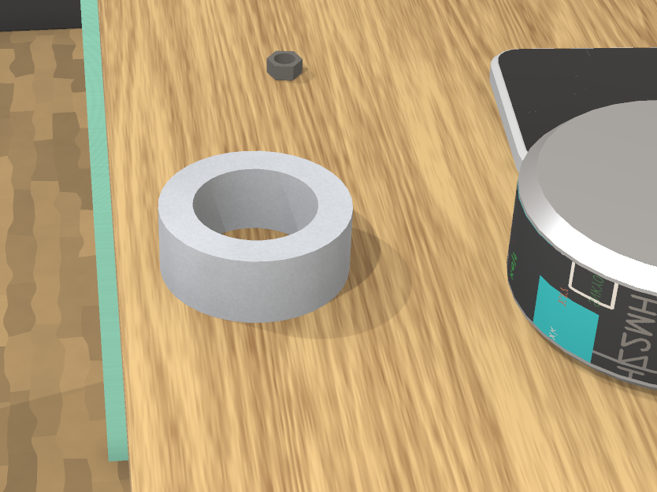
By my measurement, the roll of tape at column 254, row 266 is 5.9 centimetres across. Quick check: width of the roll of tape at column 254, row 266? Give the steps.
Actual size: about 5.9 cm, as given
There's nothing to calculate: the width is 5.9 cm.
